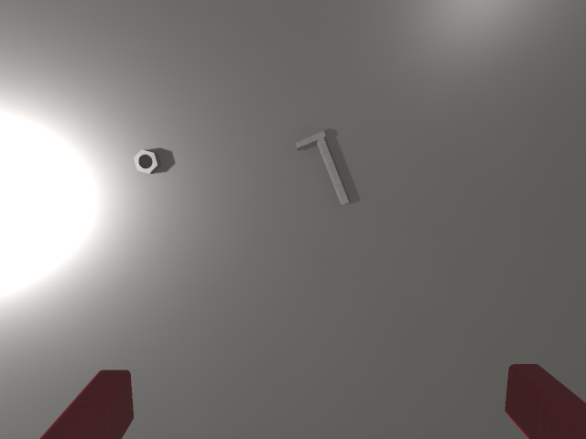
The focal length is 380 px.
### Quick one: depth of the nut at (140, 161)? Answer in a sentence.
The z-distance from the camera to the nut at (140, 161) is 0.282 m.

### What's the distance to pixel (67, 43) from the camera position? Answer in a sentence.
Along the camera's viewing axis, pixel (67, 43) is 0.276 m out.

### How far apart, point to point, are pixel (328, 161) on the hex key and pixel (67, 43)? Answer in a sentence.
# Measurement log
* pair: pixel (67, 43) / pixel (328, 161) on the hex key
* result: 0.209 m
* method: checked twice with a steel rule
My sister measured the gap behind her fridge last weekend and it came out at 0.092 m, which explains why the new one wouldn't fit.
Measured point to point, pixel (328, 161) on the hex key and pixel (67, 43) are 0.209 m apart.

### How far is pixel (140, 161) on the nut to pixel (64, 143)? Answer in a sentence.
From pixel (140, 161) on the nut to pixel (64, 143) it is 0.061 m.

